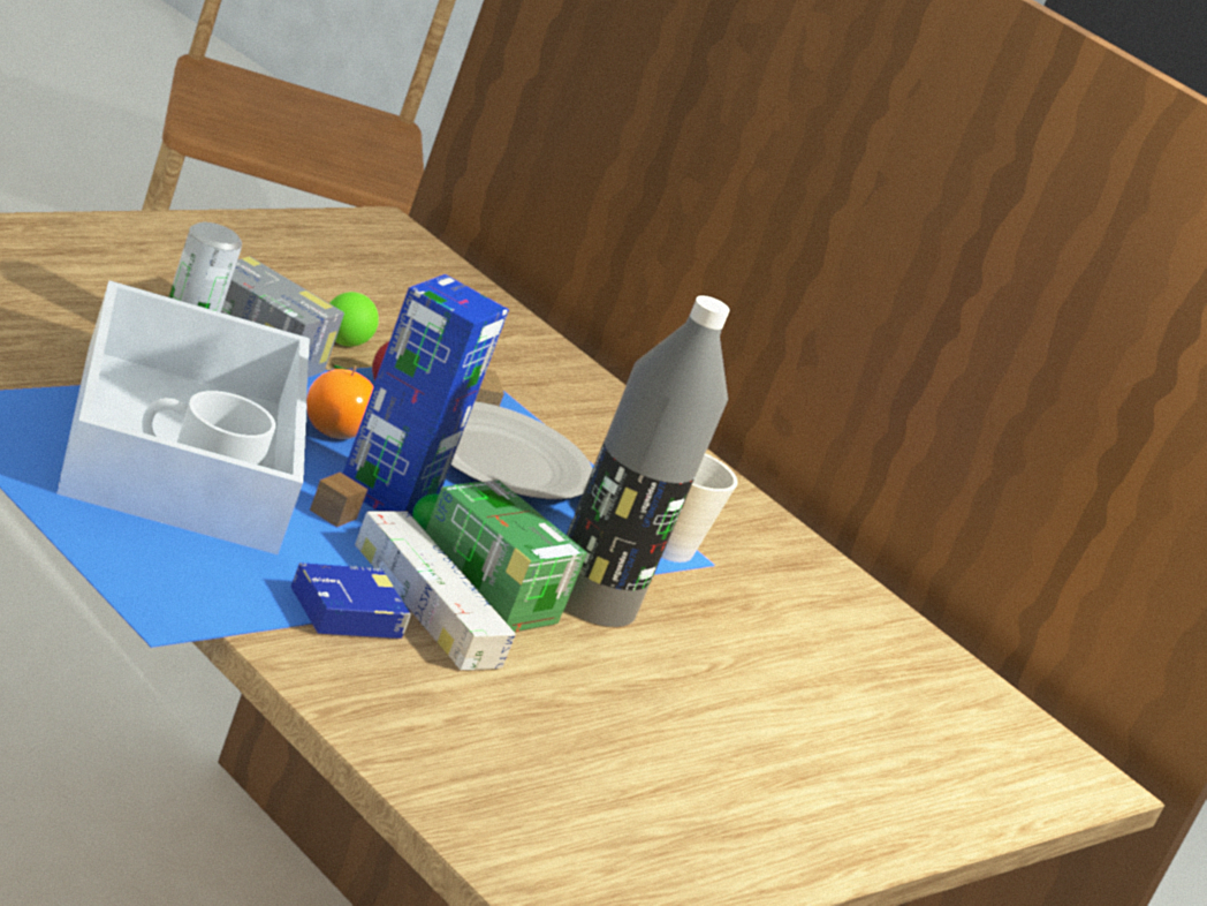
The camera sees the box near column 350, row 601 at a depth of 2.26 m.
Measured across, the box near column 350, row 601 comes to 0.09 m.
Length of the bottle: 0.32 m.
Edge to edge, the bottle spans 0.09 m.
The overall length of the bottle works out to 0.32 m.
